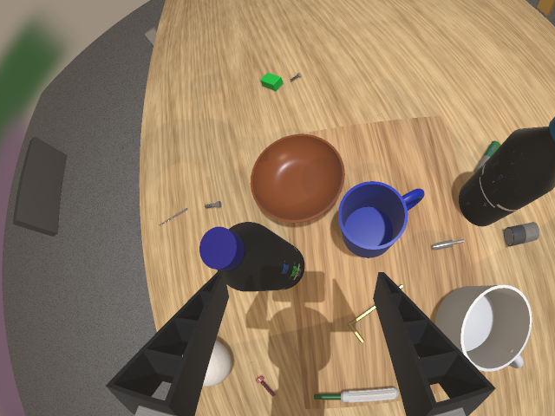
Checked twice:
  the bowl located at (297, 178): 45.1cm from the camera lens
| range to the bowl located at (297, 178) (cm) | 45.1 |
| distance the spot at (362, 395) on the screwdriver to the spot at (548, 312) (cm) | 37 |
